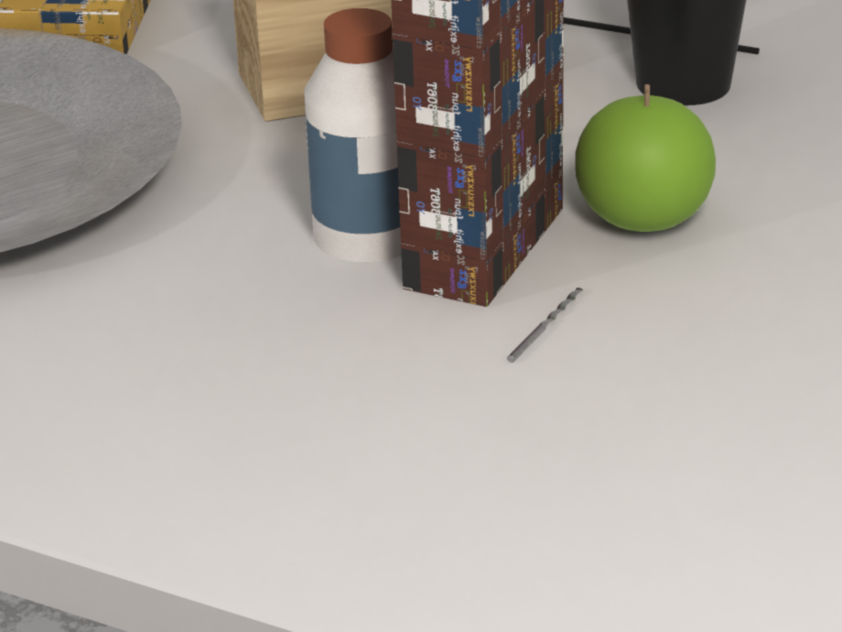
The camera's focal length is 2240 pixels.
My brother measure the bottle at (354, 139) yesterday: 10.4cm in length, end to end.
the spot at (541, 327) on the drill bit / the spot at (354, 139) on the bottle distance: 10.7cm
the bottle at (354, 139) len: 10.4cm
